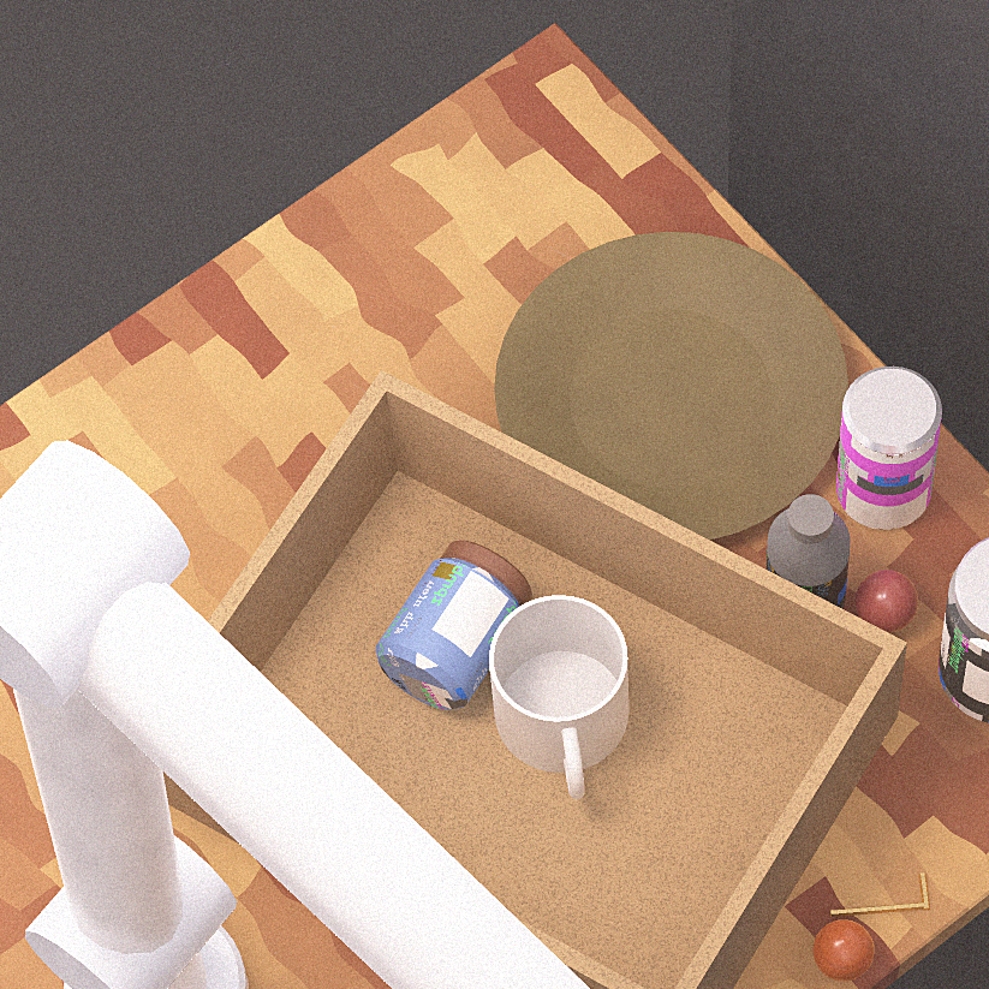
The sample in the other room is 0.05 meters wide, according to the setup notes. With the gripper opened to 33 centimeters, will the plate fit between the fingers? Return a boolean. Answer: True
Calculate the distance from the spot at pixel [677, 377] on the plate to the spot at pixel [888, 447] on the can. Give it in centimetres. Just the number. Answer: 22
